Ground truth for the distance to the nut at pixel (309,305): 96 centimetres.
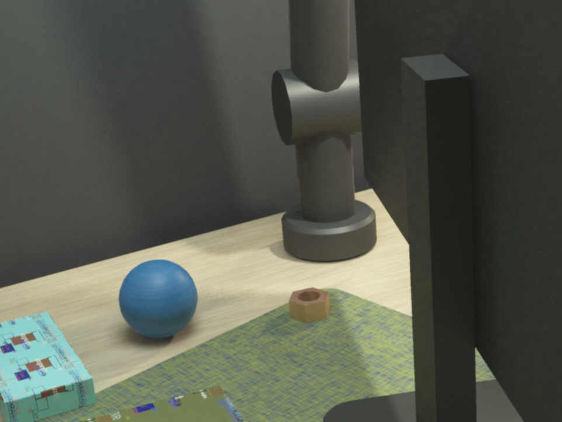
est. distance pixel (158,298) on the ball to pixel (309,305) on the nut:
13 centimetres
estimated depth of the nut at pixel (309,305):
96 centimetres
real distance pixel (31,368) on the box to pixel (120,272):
23.5 centimetres
